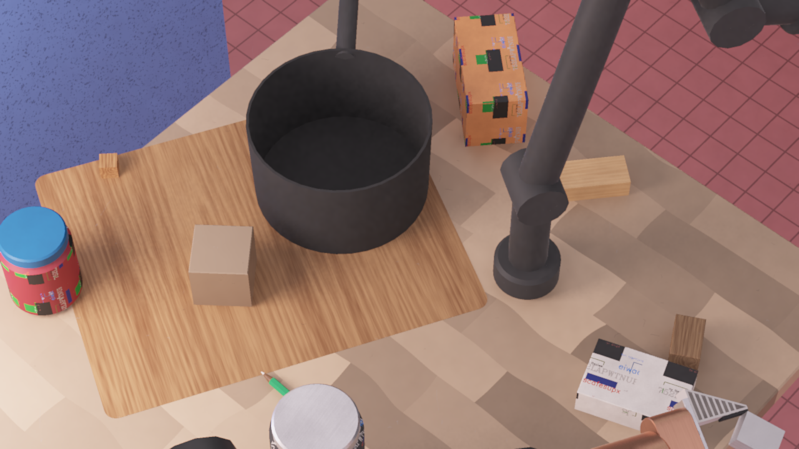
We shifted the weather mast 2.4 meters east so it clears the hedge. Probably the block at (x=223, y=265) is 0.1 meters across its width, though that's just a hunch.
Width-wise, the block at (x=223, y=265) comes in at 0.07 meters.
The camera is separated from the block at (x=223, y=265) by 1.94 meters.
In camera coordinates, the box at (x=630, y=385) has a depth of 1.89 meters.
